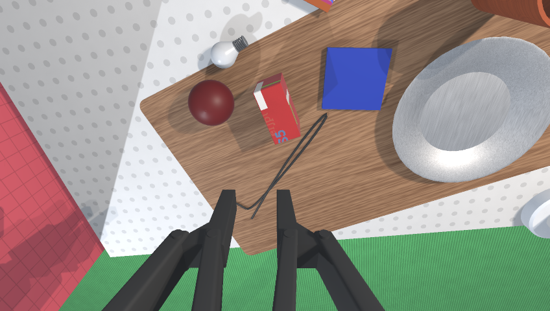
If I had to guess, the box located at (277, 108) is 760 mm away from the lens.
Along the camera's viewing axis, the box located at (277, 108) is 319 mm out.
